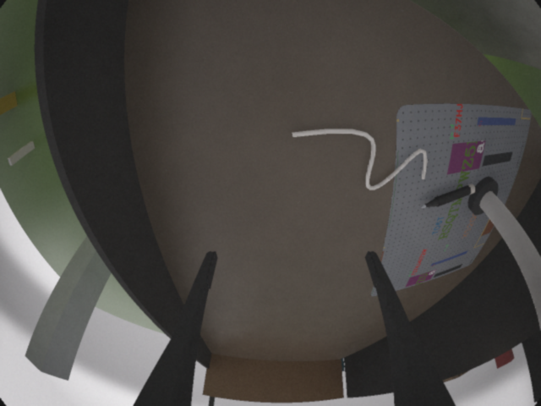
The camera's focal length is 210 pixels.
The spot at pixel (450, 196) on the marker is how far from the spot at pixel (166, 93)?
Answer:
47.9 centimetres
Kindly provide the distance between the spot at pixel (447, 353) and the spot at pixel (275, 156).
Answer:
103.3 centimetres
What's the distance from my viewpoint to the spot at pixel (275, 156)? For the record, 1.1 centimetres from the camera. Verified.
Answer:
About 27.2 centimetres, going by the photo. Is 1.1 centimetres a typo?
